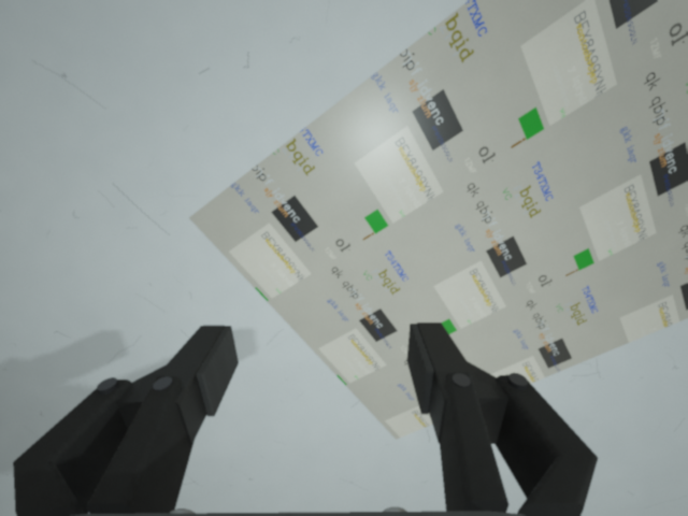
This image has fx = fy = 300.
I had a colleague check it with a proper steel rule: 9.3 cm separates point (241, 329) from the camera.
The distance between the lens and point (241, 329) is 9.3 cm.
